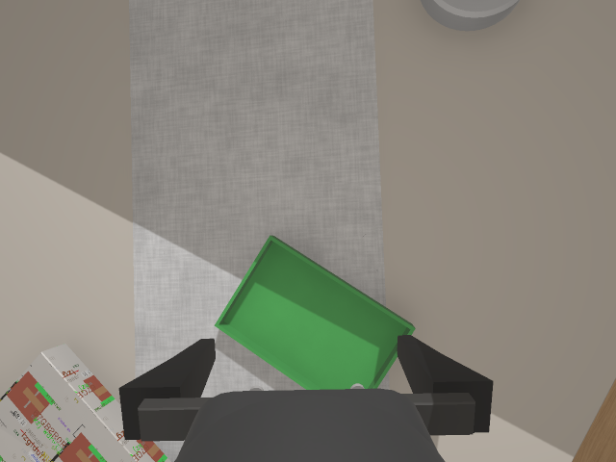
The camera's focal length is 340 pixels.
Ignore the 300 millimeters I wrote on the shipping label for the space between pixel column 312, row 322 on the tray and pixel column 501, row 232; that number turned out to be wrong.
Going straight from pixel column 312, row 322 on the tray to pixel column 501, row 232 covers 180 millimeters.
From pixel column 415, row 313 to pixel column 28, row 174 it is 401 millimeters.
